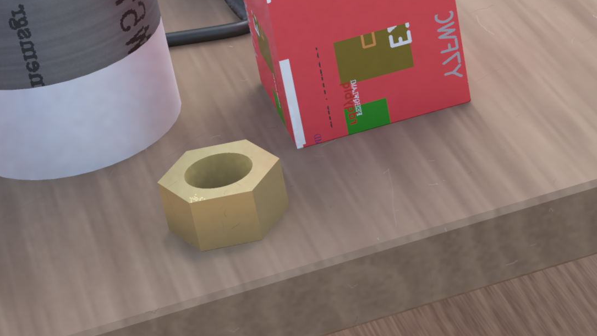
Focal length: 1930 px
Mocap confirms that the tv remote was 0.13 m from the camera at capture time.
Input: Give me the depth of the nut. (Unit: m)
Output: 0.672
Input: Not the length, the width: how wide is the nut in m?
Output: 0.044
